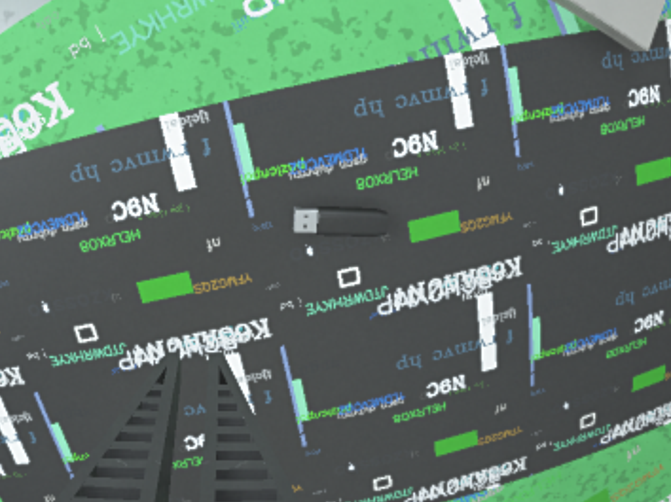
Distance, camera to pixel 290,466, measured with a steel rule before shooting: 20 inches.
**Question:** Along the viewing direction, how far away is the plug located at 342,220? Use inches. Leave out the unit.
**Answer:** 17

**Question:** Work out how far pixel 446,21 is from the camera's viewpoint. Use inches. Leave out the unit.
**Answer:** 16

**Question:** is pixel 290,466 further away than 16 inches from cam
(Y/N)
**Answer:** Y

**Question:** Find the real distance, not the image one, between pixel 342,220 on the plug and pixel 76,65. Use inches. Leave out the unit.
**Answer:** 8

